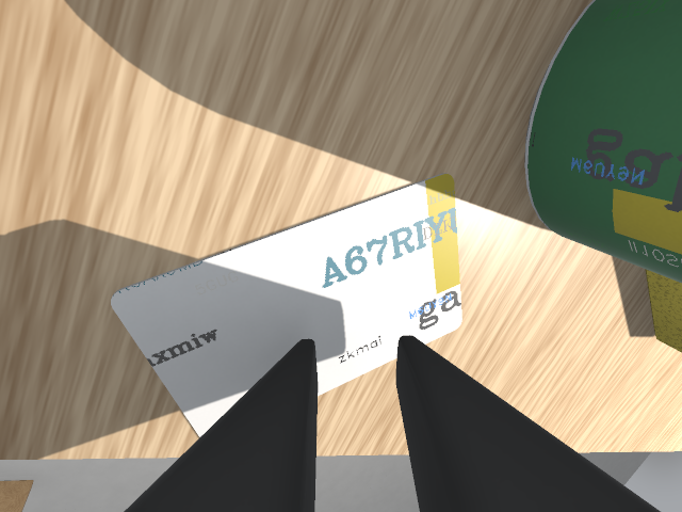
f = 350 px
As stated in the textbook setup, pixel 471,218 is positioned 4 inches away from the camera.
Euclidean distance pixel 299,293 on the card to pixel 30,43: 2.6 inches
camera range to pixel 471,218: 4 inches
